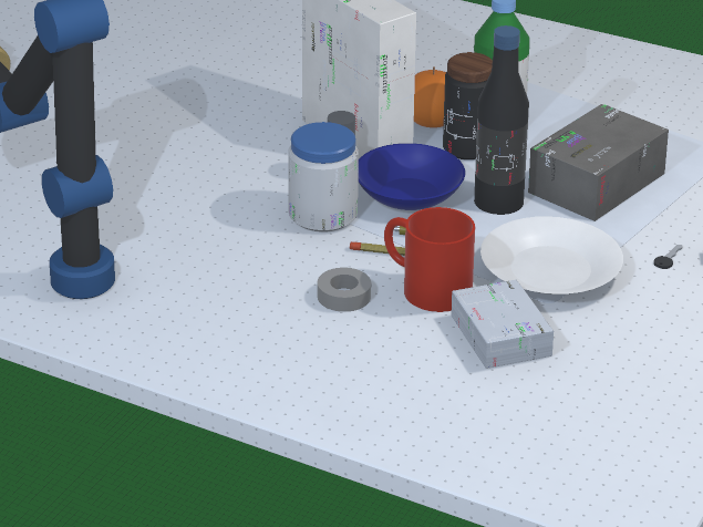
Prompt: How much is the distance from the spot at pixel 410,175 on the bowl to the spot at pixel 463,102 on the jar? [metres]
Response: about 0.11m

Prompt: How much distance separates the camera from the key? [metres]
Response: about 2.39m

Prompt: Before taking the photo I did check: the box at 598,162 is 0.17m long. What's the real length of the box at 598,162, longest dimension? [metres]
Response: 0.17m

